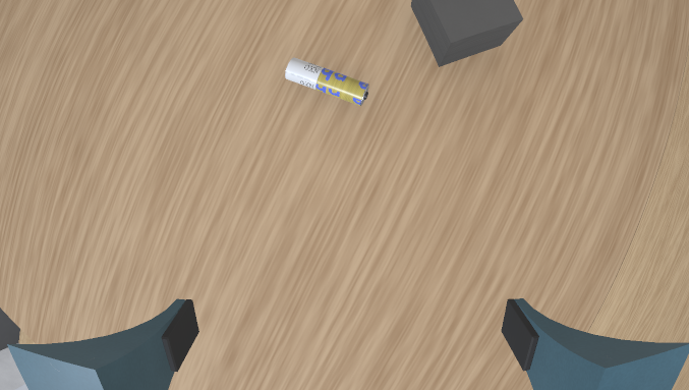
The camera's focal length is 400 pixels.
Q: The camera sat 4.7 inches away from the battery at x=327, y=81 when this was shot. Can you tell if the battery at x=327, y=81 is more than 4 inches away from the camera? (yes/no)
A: yes
